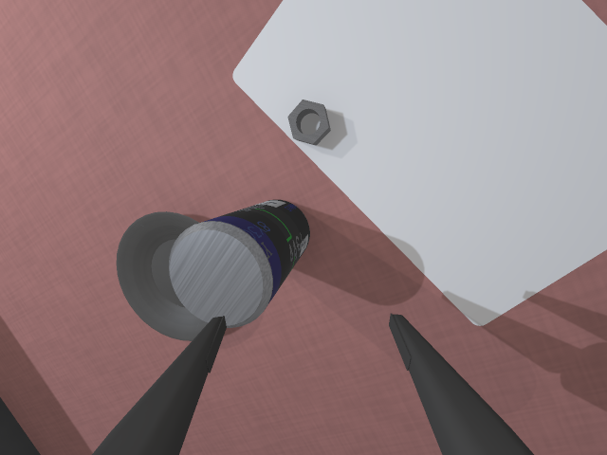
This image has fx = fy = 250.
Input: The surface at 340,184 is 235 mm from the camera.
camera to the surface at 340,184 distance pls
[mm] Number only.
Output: 235
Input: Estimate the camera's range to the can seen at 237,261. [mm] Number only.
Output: 136
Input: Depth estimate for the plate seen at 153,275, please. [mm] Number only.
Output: 299
